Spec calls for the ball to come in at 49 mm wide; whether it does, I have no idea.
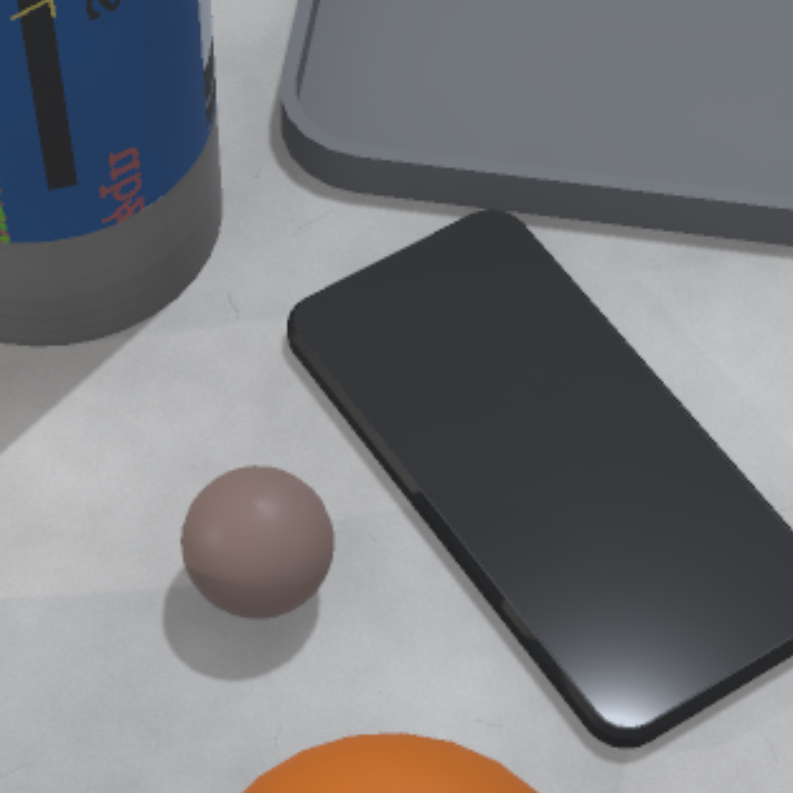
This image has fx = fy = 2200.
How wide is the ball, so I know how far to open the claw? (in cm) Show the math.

Depth ~ 48.5 cm
Endpoints: (204, 489), (312, 597)
Span in pixels = sqrt((312 - 204)**2 + (597 - 489)**2) = 153 px
Physical span = depth * span in pixels / focal length = 48.5 * 153 / 2200 = 3.4 cm
